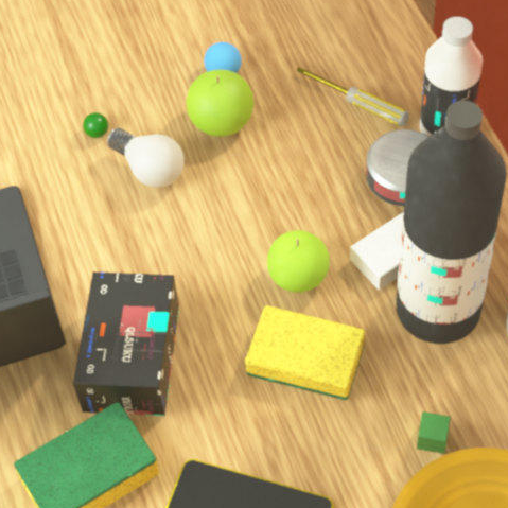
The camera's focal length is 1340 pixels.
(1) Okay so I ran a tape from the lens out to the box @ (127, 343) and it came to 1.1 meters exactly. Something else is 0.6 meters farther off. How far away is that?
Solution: It works out to 1.7 meters.
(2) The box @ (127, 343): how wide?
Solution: The box @ (127, 343) has a width of 0.08 meters.
